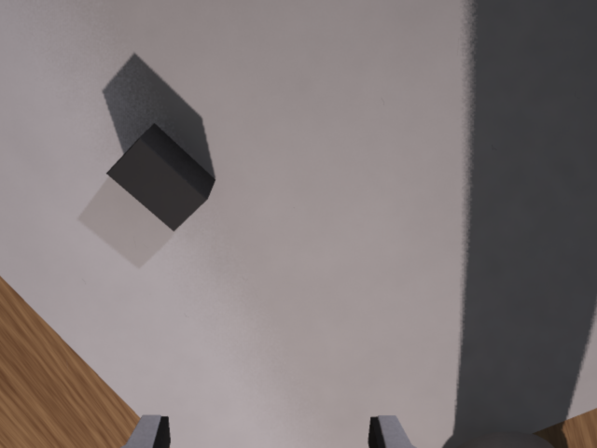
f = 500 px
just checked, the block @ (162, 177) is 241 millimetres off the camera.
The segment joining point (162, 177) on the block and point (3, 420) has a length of 237 millimetres.
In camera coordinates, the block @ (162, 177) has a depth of 241 millimetres.
